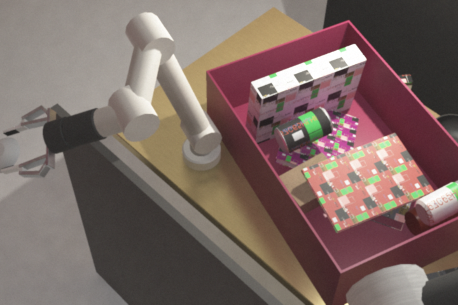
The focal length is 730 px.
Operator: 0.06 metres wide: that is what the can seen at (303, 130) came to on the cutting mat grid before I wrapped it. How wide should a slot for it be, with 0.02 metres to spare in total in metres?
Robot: 0.08
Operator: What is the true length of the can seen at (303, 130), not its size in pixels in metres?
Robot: 0.12
